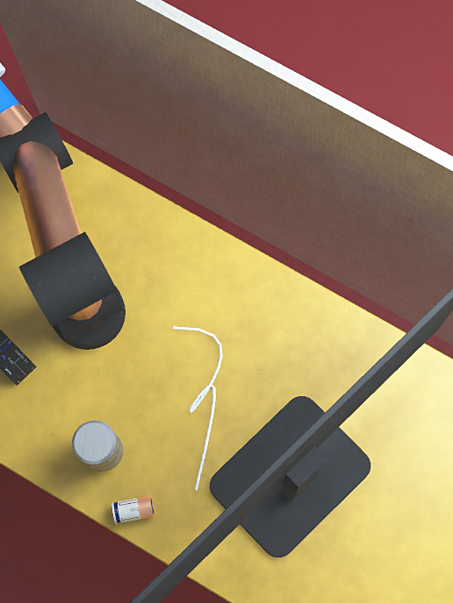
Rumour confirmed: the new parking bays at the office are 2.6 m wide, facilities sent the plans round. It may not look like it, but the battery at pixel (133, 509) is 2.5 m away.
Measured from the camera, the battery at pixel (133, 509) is 2.5 m away.
